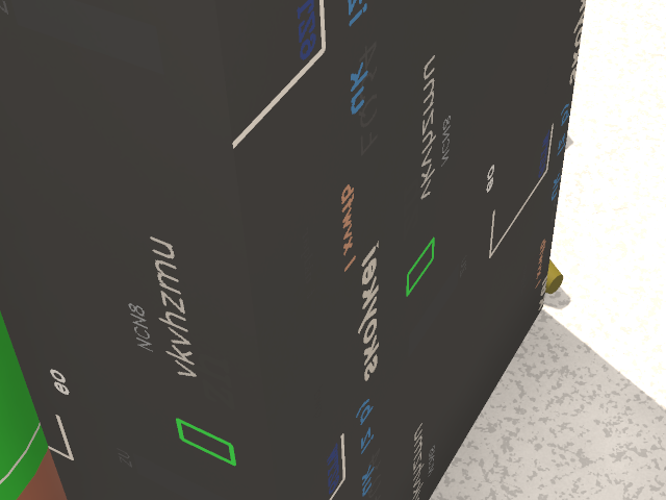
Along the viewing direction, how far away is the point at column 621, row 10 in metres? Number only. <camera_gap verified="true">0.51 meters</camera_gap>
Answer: 0.51
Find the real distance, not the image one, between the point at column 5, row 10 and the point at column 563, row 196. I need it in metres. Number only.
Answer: 0.29
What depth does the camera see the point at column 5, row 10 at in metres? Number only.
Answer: 0.17
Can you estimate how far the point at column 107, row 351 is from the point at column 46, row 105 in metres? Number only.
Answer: 0.06
